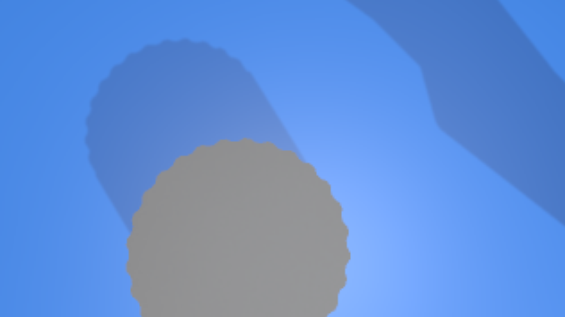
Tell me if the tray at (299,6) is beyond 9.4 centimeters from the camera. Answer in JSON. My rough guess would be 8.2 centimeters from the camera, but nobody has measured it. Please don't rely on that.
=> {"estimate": true}
